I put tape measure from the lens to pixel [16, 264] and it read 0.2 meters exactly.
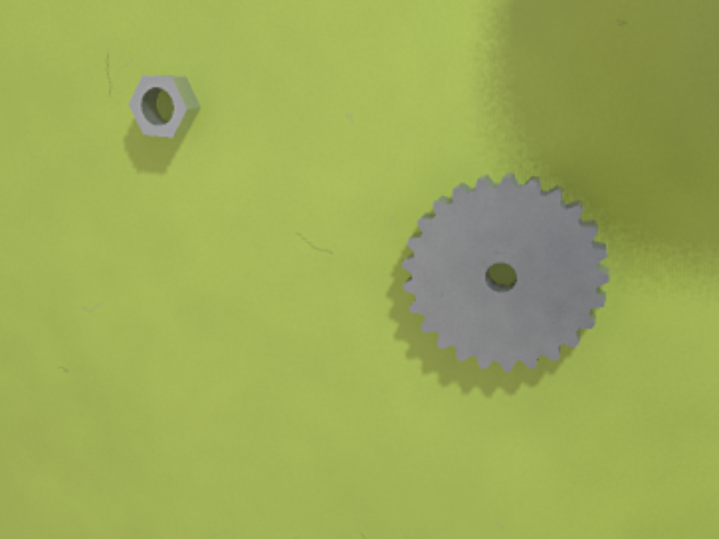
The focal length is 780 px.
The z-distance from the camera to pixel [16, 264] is 0.2 meters.
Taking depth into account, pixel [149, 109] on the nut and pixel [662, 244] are 0.111 meters apart.
